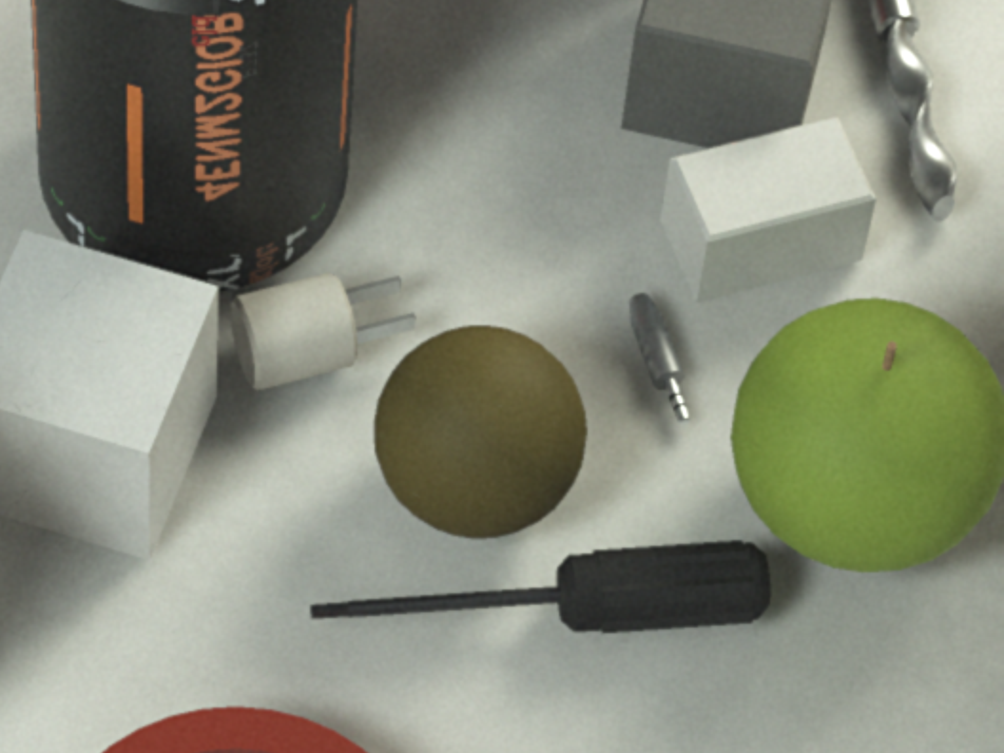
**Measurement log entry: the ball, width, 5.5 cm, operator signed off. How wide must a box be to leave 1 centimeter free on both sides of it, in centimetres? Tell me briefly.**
Going by the figure you gave, it's 7.5 centimeters.

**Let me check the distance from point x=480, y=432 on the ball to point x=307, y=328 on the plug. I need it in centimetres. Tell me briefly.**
7.1 centimeters

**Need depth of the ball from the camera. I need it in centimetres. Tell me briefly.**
Depth: 115.1 centimeters.

